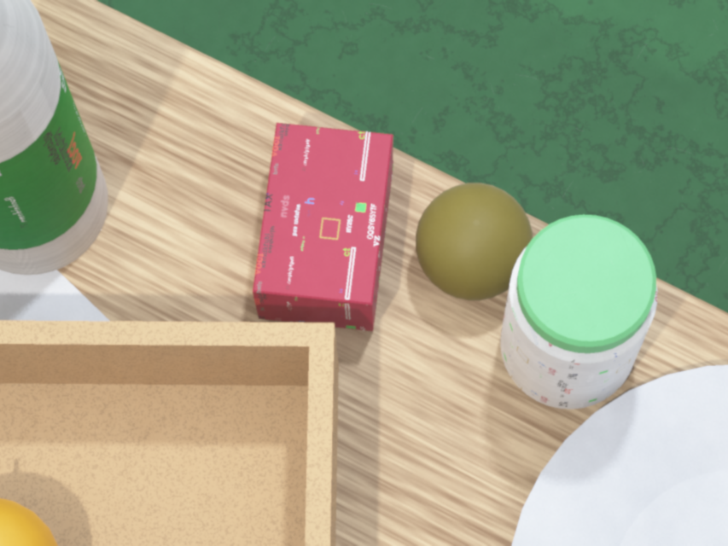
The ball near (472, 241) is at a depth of 94.5 cm.
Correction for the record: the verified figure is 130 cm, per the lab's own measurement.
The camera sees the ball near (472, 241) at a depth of 130 cm.
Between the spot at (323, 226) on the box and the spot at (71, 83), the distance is 23.1 cm.
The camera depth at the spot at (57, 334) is 125.7 cm.
